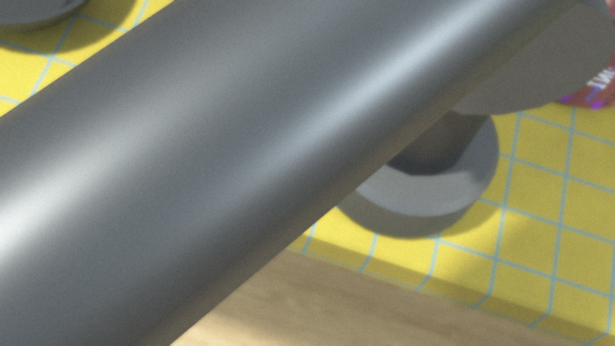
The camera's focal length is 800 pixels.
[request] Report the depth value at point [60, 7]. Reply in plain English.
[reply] Point [60, 7] is at a depth of 435 millimetres.
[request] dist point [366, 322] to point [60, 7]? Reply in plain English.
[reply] Measured in 3D, the distance from point [366, 322] to point [60, 7] is 703 millimetres.
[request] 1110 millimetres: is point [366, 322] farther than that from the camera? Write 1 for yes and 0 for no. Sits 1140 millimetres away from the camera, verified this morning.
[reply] 1
